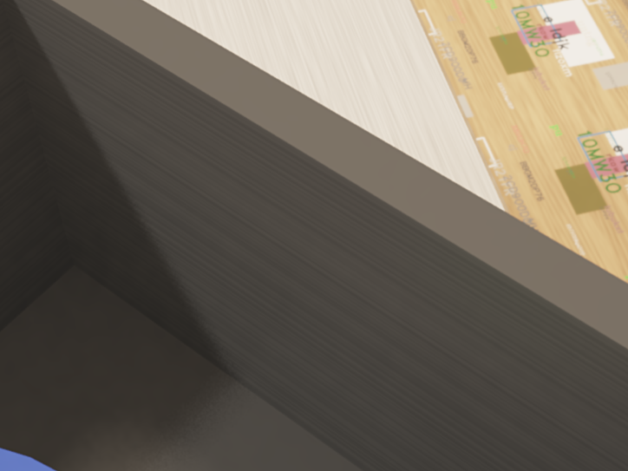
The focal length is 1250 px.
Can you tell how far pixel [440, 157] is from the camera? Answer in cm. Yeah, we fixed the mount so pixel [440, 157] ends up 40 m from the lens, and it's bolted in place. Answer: That 40 m doesn't fit this picture. I'd estimate 40.3 centimeters.
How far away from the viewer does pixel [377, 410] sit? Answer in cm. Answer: 30.3 centimeters
